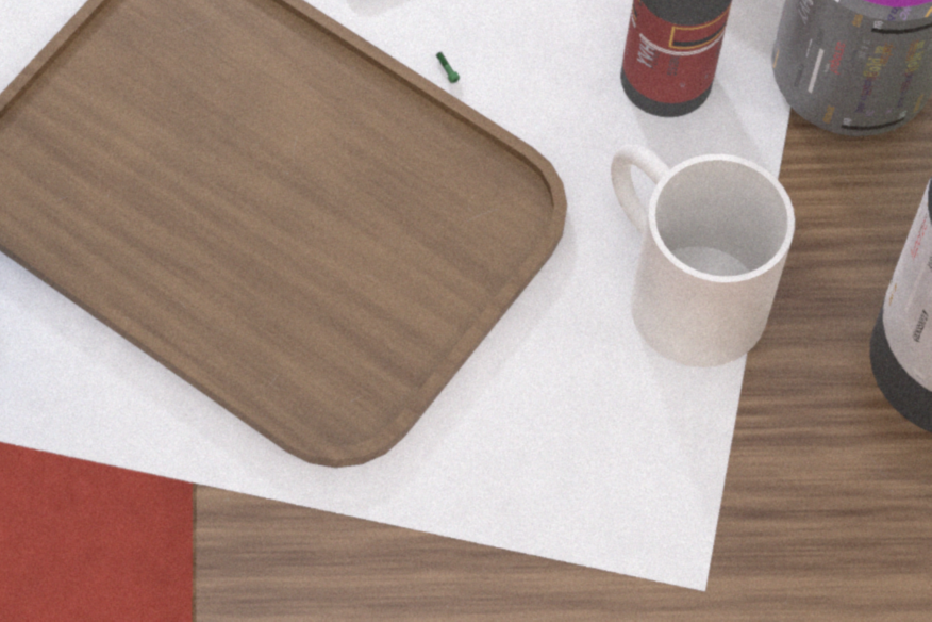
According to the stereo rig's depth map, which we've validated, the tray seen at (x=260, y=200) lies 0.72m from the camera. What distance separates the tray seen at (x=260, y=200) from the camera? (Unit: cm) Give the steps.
Depth ≈ 72.0 cm (given)
Answer: 72.0 cm
